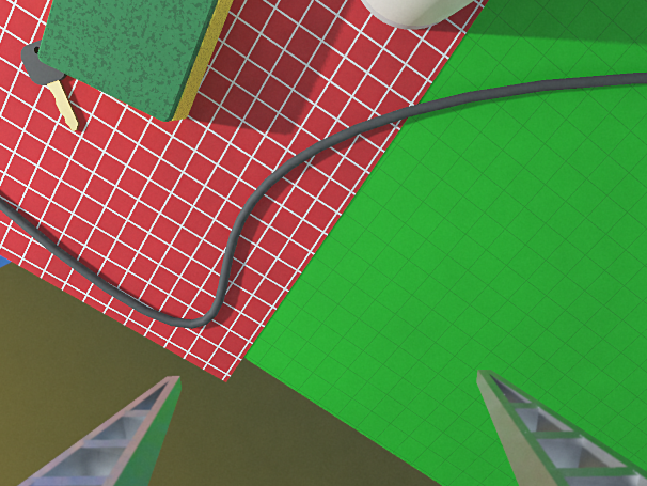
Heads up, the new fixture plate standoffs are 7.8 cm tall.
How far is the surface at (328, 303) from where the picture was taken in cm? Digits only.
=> 31.1
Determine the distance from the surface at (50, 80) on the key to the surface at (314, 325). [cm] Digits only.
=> 21.4
